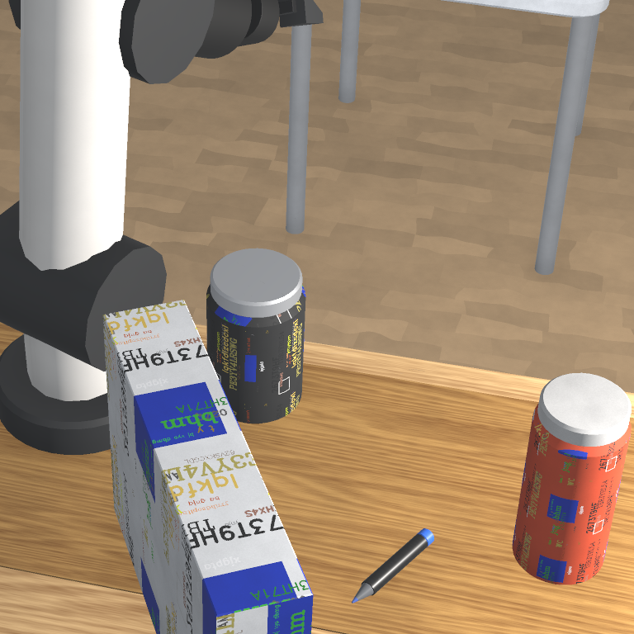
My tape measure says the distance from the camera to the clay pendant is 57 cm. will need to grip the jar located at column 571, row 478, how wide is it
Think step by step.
Distance from the camera: about 116.0 cm
Edges: (524, 469), (618, 488)
Apparent span = sqrt((618 - 524)^2 + (488 - 469)^2) = 96 px
Focal length: about 1700 px
Physical span = distance from the camera * apparent span / focal length = 116.0 * 96 / 1700 = 6.6 cm
